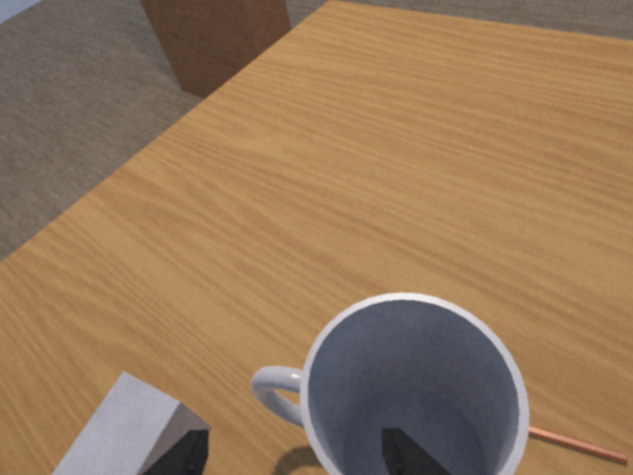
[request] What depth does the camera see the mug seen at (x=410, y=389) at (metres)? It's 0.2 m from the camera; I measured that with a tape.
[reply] 0.2 m
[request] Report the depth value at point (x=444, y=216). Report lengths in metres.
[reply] ~0.26 m
